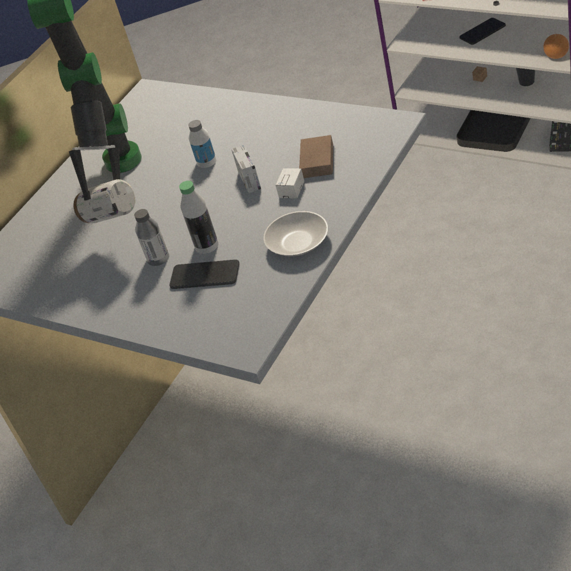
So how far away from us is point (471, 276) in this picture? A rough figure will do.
3.5 m

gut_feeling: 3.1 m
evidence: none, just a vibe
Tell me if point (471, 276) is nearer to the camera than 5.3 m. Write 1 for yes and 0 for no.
1

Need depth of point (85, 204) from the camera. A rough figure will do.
2.4 m

